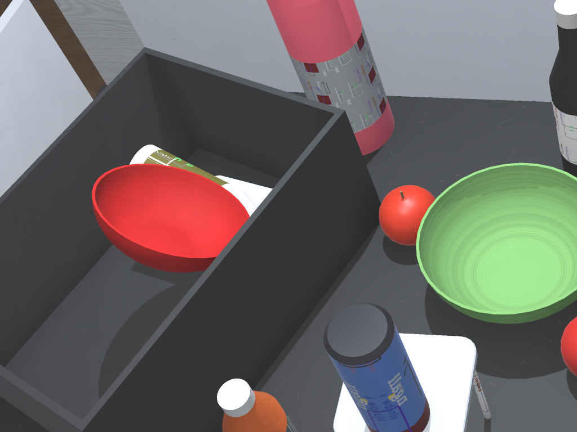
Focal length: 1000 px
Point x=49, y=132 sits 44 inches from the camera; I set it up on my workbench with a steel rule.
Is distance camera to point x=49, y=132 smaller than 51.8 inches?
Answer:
yes
